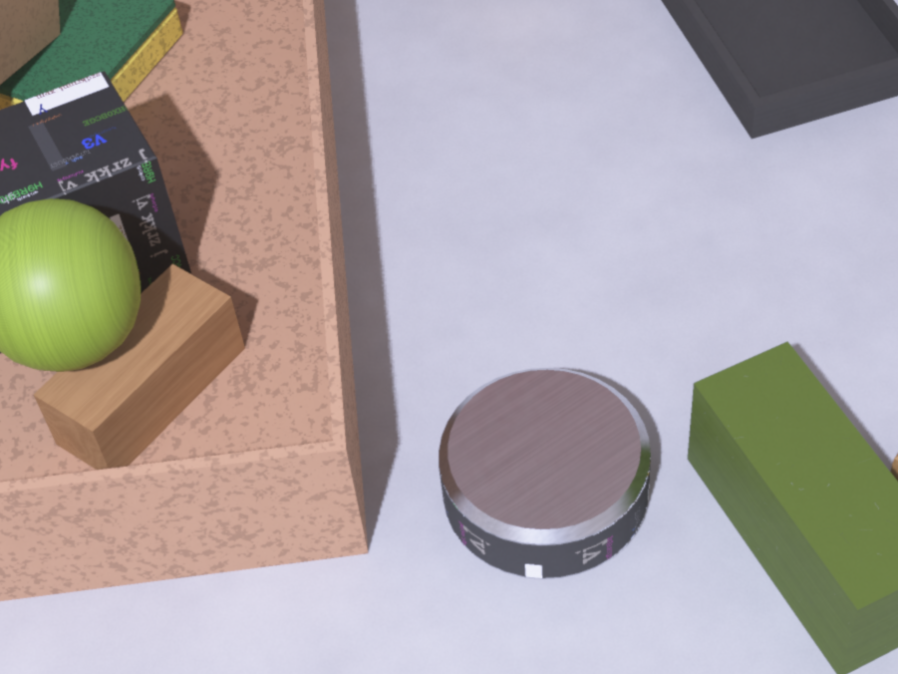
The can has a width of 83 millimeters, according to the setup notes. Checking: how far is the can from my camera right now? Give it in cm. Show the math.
Real span ≈ 8.3 cm, as given
Opposite edges: (440, 473), (649, 473)
Span in the image = 649 - 440 = 209 px
Focal length ≈ 1620 px
Distance = focal length × real span / span in the image = 1620 × 8.3 / 209 = 64.3 cm
